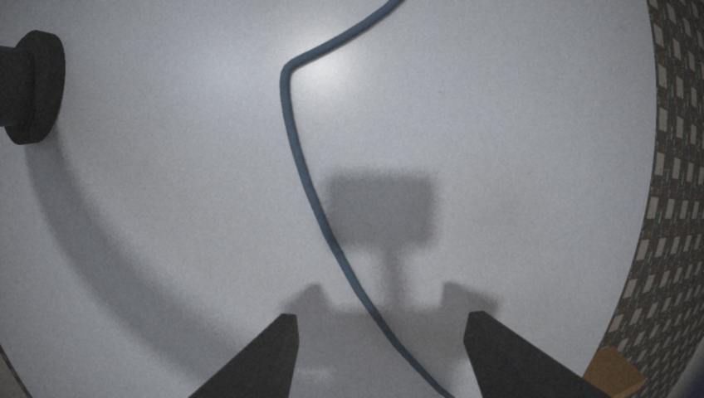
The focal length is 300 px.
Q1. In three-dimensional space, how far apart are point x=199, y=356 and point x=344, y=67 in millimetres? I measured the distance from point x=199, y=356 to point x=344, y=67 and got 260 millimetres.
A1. 260 millimetres.

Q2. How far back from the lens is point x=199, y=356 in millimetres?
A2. 214 millimetres.

